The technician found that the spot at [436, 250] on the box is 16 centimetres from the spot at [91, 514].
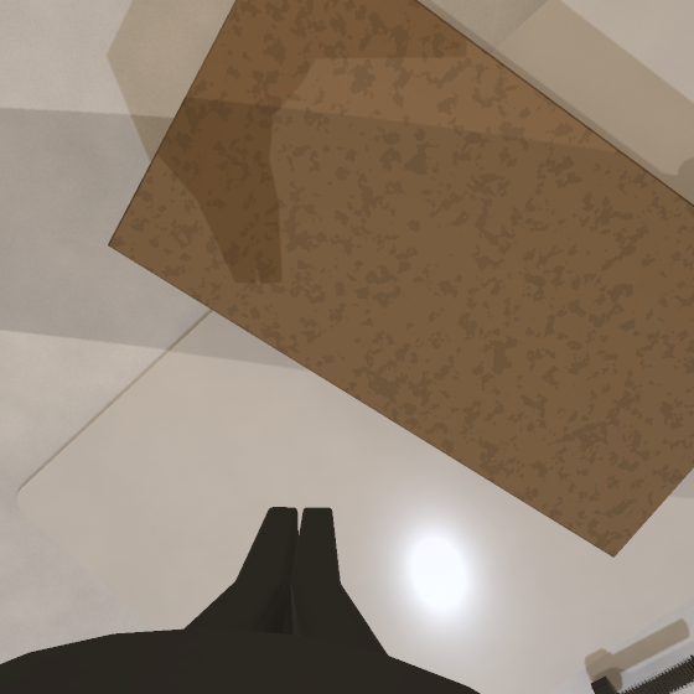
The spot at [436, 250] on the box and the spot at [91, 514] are 16 centimetres apart.
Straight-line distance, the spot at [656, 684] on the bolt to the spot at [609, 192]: 19 centimetres.
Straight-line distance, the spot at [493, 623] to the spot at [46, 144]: 23 centimetres.
